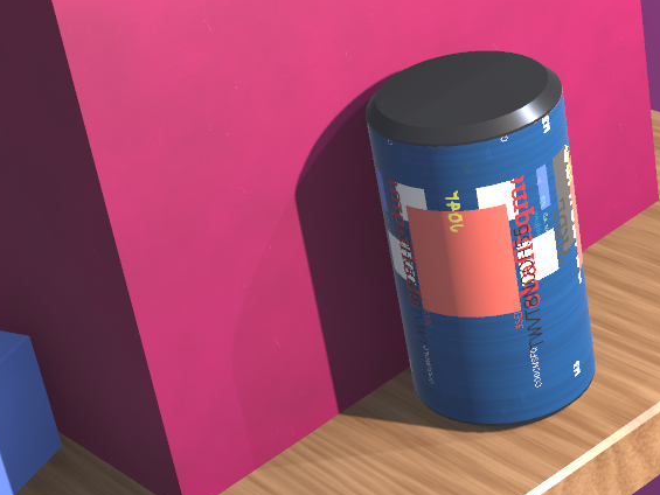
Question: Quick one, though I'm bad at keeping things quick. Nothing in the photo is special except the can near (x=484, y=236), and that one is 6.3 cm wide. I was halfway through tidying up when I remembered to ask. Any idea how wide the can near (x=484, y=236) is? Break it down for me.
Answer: Real size = 6.3 cm (given)
So the width is 6.3 cm.
